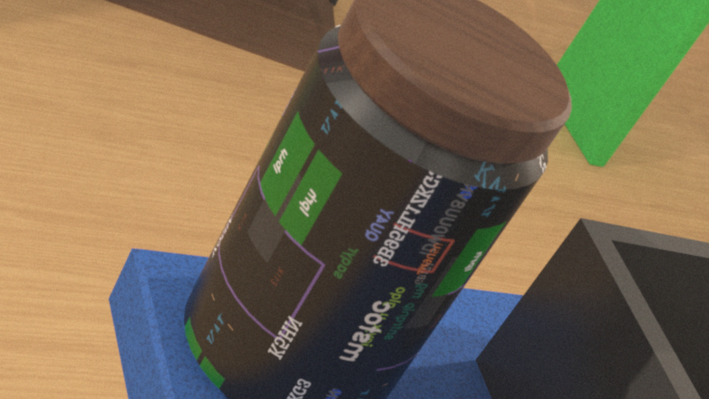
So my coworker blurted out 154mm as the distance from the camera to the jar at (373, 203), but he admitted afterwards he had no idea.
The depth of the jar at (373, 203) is 331mm.
